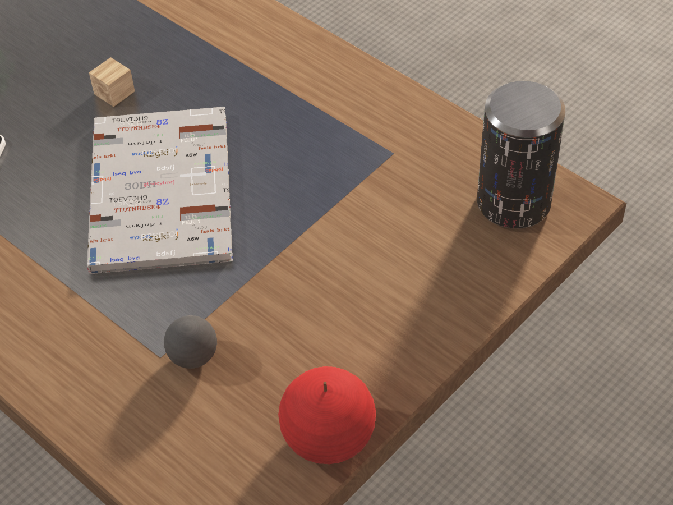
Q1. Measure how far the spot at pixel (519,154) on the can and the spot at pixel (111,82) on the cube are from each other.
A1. ~16.2 inches

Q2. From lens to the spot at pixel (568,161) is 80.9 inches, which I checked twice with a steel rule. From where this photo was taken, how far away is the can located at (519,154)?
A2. ~37.9 inches

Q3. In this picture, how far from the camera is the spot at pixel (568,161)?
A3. 80.9 inches

